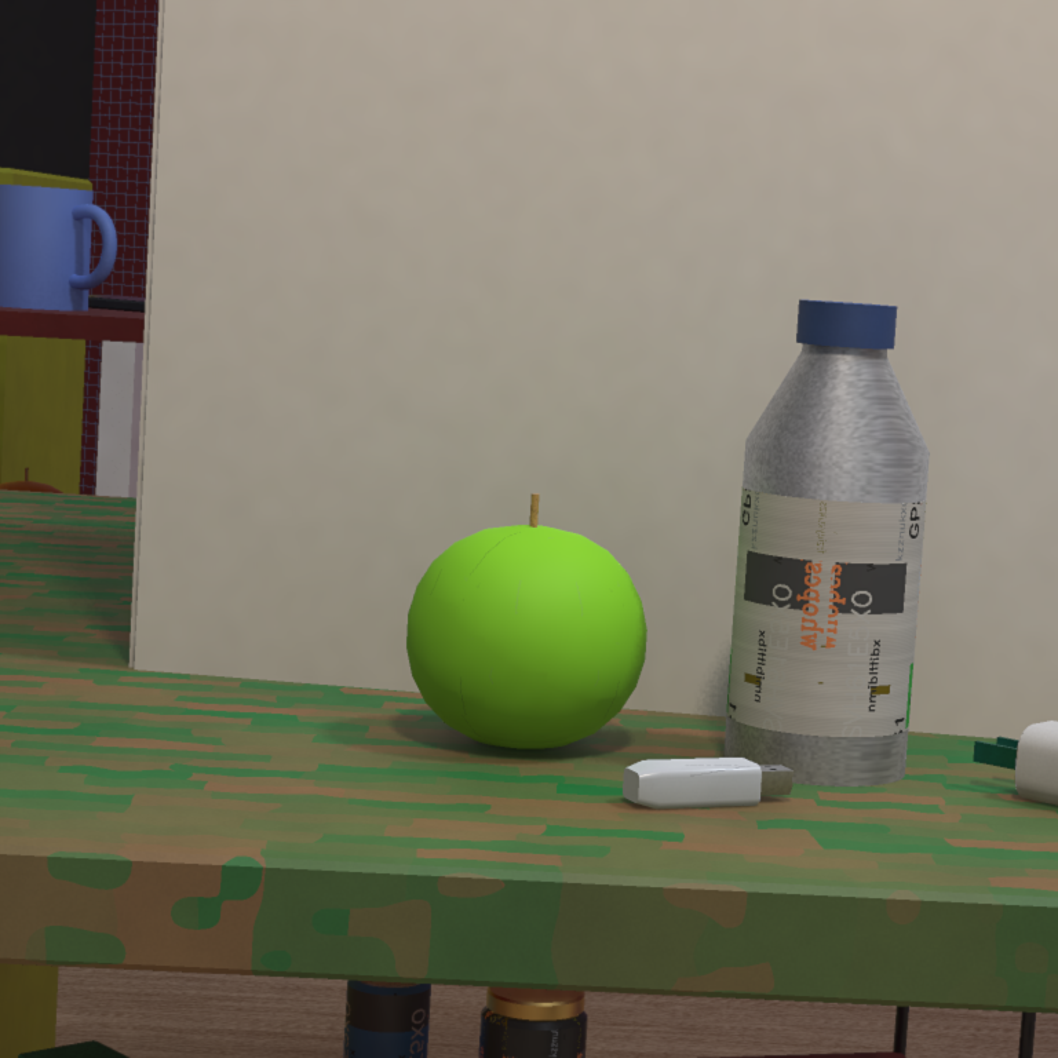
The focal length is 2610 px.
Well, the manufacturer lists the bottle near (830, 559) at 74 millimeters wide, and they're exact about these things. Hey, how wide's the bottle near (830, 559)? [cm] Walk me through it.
Physical span = 7.4 cm, as given
No estimate is needed, so the answer is 7.4 cm.
